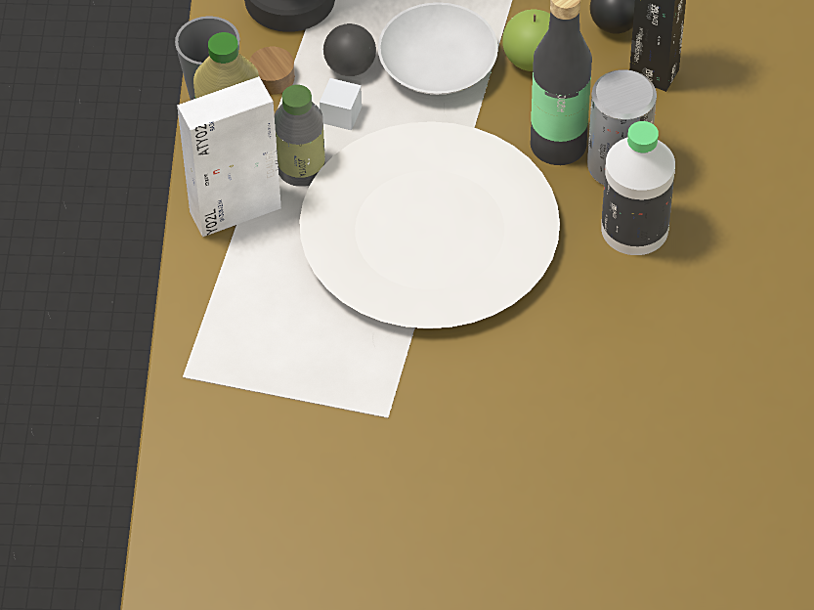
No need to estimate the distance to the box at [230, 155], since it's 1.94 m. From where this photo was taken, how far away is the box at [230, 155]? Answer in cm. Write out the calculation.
Distance ≈ 194.0 cm, as given
There's nothing to calculate: the depth is 194.0 cm.
